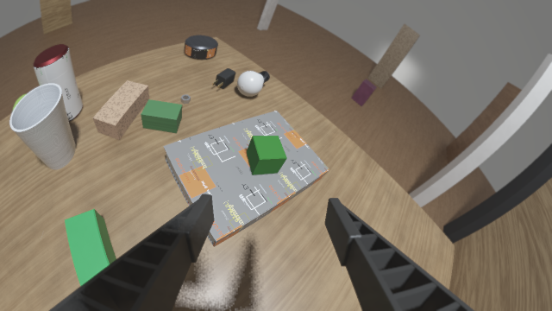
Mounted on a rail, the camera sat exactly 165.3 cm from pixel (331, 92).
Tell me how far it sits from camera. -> You said it's 165.3 cm.
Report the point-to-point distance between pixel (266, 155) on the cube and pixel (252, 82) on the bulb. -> Straight line: 15.8 cm.
